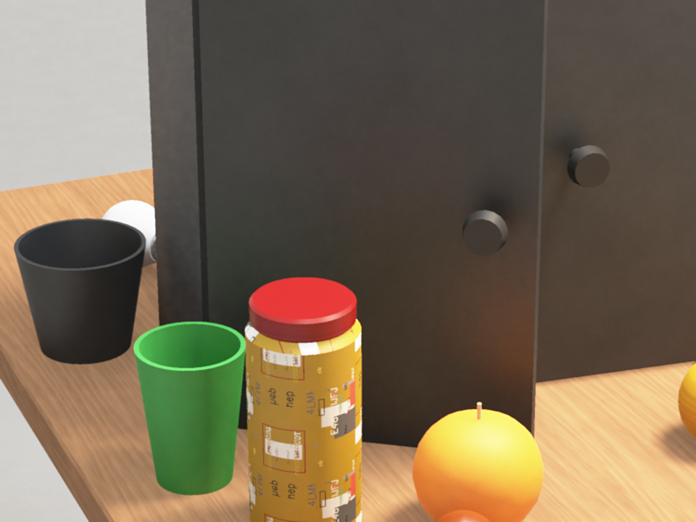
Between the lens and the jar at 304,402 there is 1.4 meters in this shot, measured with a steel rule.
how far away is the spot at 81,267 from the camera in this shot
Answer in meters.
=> 1.75
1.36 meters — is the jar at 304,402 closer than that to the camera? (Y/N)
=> N
